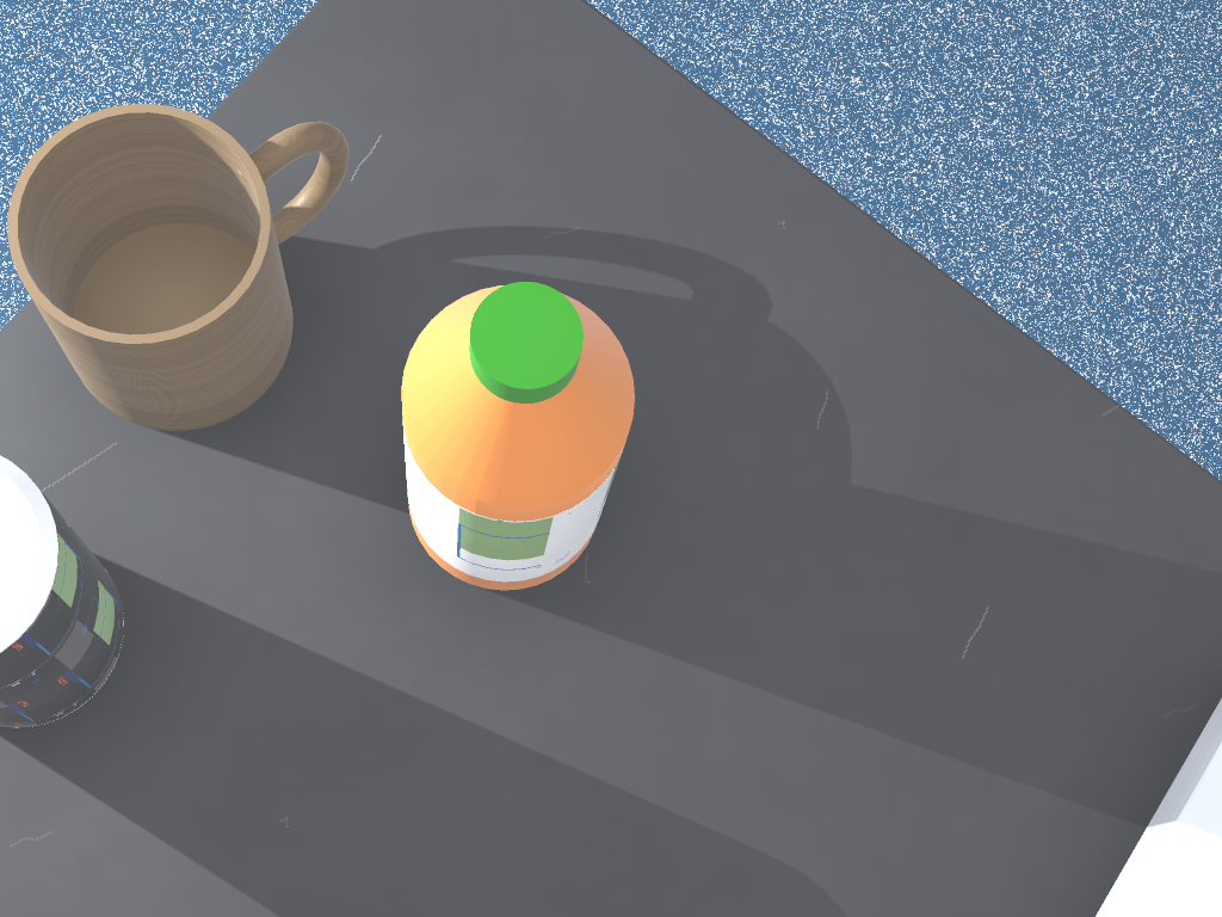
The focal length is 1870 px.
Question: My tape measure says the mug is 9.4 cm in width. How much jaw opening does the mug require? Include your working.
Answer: Real size = 9.4 cm (your figure)
Answer: 9.4 cm
